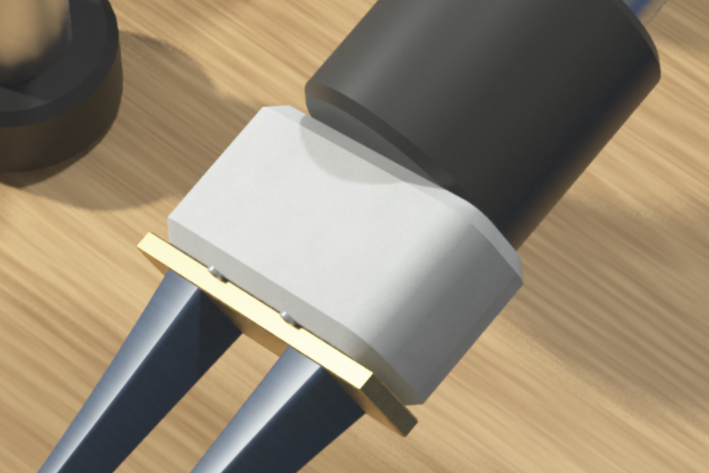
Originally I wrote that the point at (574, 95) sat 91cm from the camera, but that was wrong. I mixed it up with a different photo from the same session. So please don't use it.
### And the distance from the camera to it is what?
Looks like 82cm.

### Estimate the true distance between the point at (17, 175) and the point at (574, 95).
38cm or so.

